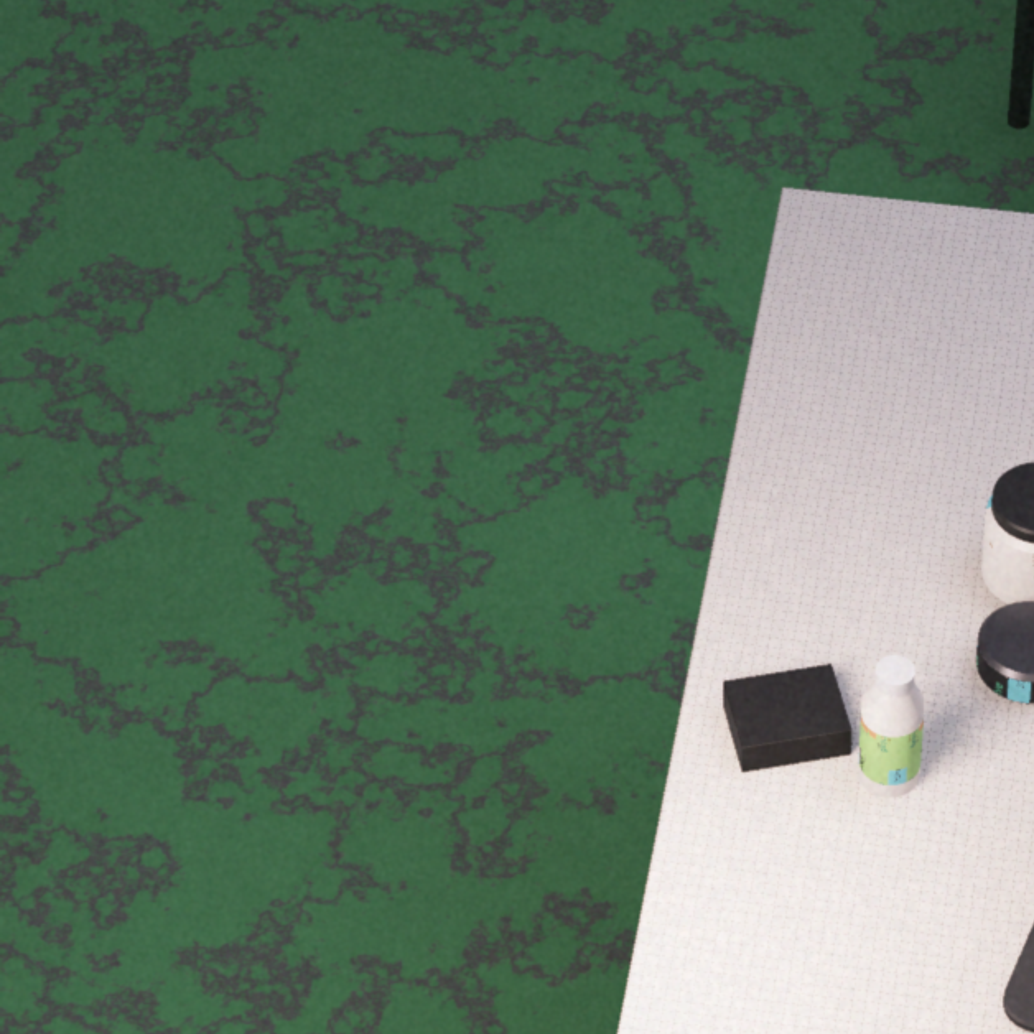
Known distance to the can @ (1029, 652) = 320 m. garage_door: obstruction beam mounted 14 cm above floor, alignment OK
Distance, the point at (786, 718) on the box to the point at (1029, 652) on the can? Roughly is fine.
20 cm

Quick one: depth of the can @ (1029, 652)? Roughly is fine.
I think there's been a mix-up: it looks like 324 cm, not 320 m.

